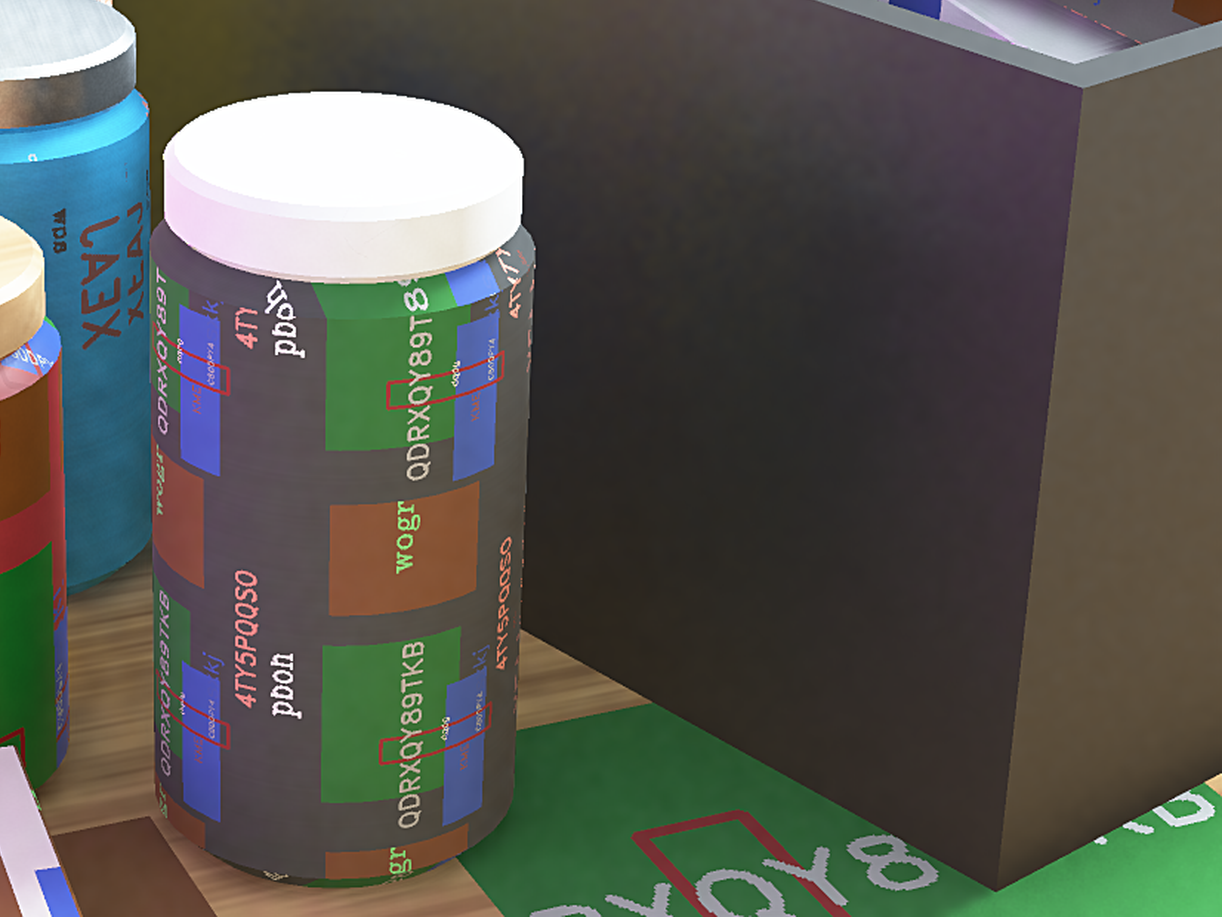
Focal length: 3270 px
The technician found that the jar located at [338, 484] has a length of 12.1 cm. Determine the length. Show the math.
Real size ≈ 12.1 cm (as stated)
So the length is 12.1 cm.
